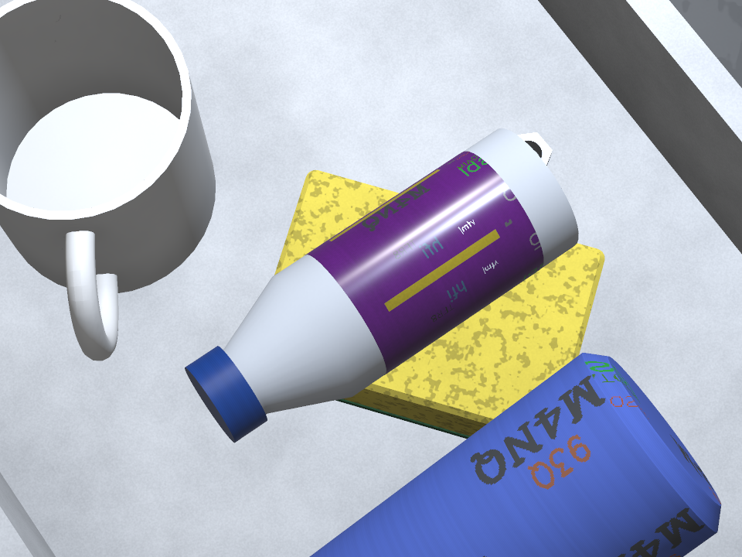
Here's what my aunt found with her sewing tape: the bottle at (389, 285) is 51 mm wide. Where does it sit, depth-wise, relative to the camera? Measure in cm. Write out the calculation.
True span ~ 5.1 cm (your figure)
Edge pixels: (340, 232), (419, 350)
Span in the image = sqrt((419 - 340)**2 + (350 - 232)**2) = 142 px
Focal length ~ 1730 px
Distance from the camera = focal length * true span / span in the image = 1730 * 5.1 / 142 = 62.1 cm
